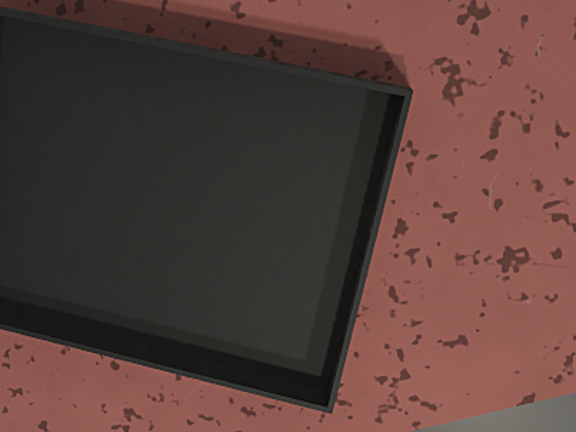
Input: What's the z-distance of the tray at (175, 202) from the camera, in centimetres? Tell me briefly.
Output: About 34.5 cm from the camera.
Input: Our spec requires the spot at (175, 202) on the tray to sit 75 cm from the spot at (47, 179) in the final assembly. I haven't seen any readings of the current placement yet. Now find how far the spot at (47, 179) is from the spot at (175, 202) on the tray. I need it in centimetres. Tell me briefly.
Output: That's roughly 6.5 cm.
